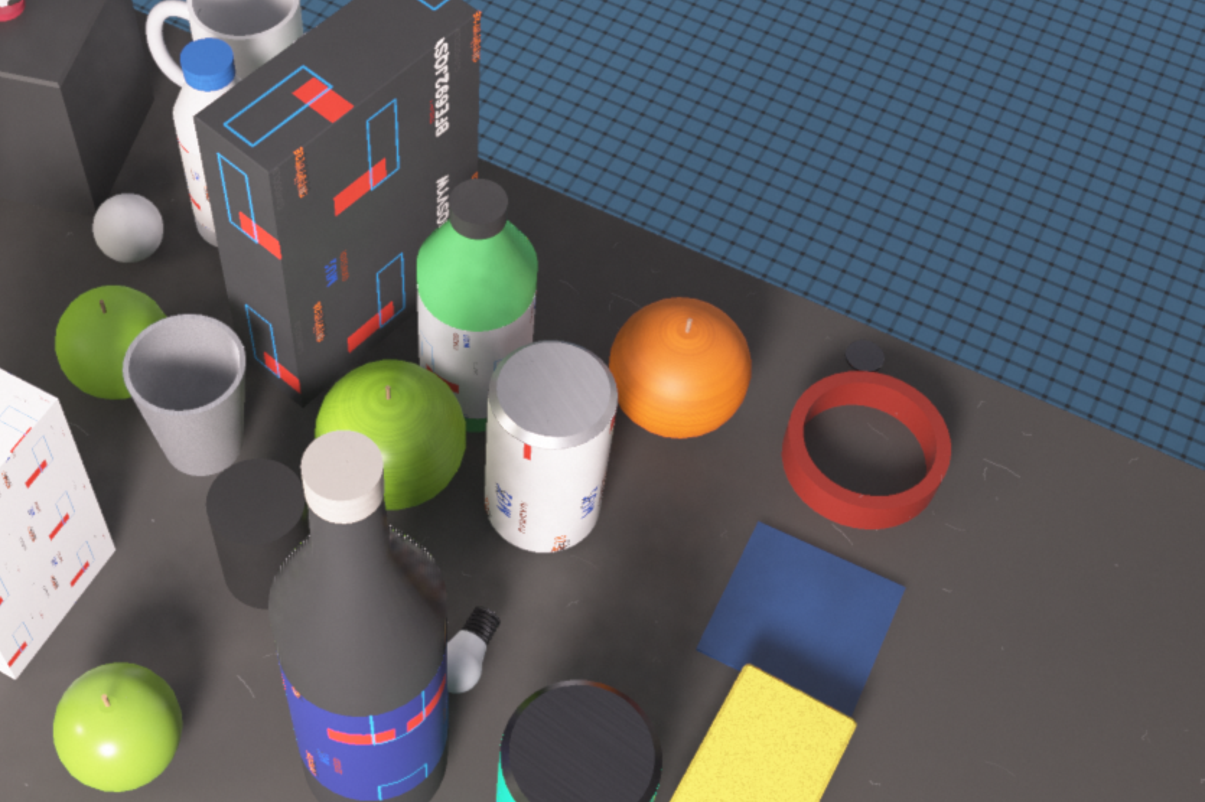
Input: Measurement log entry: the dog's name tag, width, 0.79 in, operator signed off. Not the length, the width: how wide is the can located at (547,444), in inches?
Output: 2.5 in.
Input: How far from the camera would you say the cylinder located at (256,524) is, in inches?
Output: 32.7 in.
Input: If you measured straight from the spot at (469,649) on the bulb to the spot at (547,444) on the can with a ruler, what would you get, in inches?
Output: 4.9 in.
